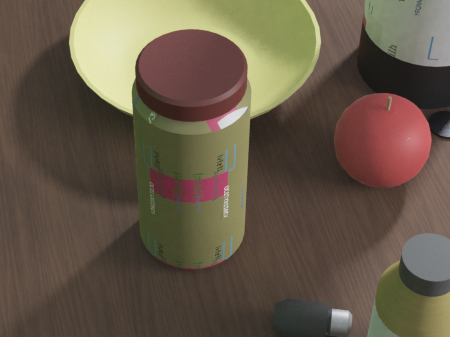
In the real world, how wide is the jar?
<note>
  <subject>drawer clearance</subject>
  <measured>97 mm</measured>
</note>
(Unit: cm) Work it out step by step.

Distance ≈ 62.3 cm
Edges: (135, 146), (248, 151)
Apparent span = √((248 - 135)² + (151 - 146)²) = 113 px
Focal length ≈ 1120 px
Real span = distance × apparent span / focal length = 62.3 × 113 / 1120 = 6.3 cm
